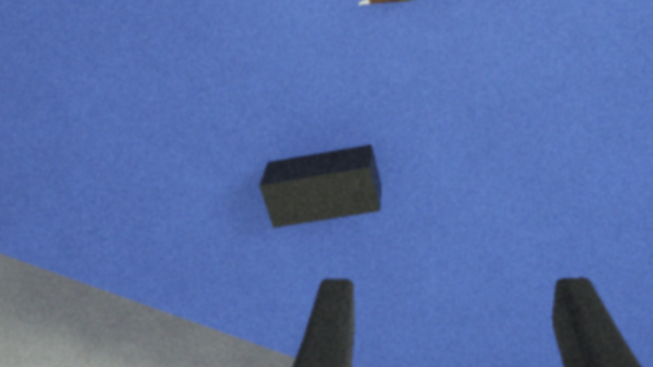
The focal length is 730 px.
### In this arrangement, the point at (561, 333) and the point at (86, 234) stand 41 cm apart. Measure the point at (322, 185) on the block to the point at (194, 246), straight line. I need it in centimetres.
I get 11 cm.

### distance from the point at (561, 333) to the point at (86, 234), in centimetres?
I'll go with the given 41 cm.

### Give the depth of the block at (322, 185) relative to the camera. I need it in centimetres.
The depth is 42 cm.

